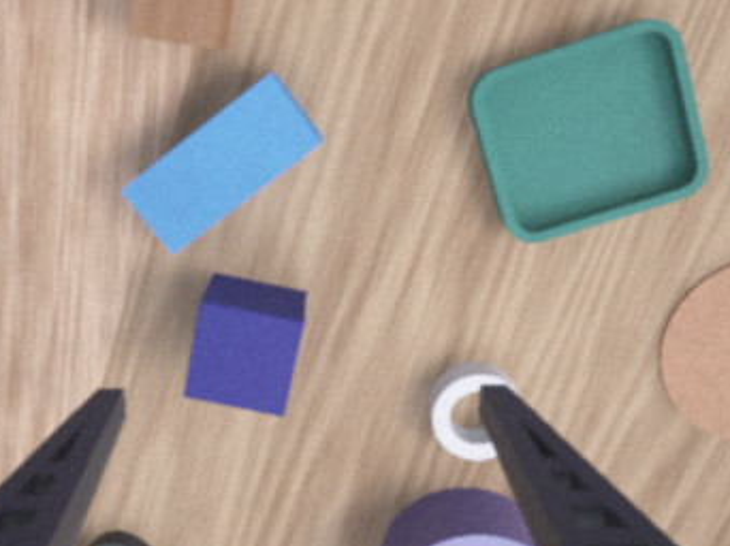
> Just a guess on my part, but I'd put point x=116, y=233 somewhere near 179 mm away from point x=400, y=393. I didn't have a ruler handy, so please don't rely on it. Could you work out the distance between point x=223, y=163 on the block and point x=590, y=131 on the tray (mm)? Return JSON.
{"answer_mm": 186}
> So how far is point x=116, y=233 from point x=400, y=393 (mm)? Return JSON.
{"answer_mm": 180}
